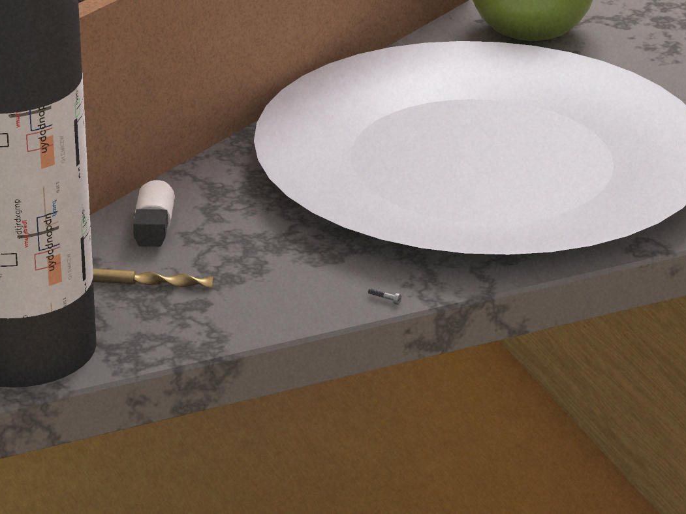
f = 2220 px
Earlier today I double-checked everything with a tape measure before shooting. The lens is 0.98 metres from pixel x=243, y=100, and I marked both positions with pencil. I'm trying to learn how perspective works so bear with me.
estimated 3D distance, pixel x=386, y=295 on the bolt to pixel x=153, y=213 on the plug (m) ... 0.11
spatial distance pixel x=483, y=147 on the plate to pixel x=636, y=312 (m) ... 0.76
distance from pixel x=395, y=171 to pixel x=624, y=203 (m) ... 0.1
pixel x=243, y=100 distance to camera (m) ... 0.98
